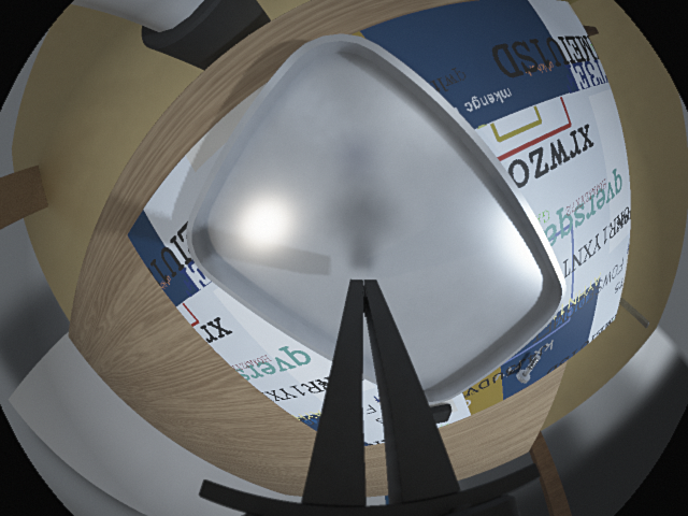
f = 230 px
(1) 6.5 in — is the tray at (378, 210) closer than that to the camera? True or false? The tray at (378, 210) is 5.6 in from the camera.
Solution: true
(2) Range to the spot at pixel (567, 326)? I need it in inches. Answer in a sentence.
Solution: The spot at pixel (567, 326) has a depth from the camera of 7.2 in.
